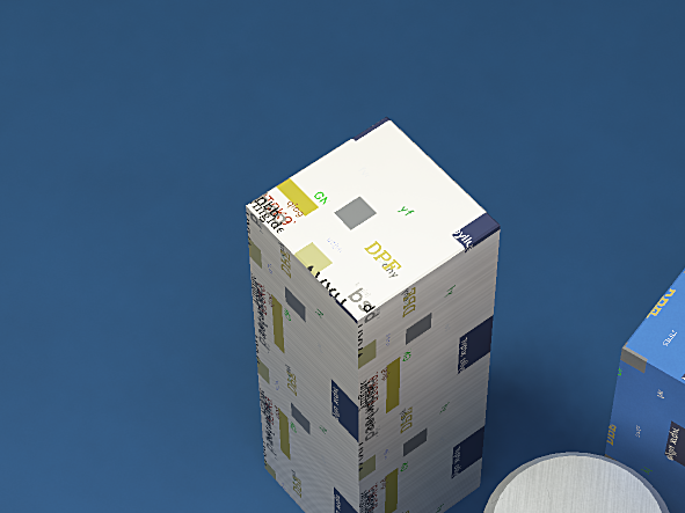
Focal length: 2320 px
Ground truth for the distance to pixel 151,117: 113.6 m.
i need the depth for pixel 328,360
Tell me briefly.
87.9 centimeters.
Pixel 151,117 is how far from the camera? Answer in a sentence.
Roughly 113.6 centimeters. The 113.6 m figure must have the wrong number or unit.
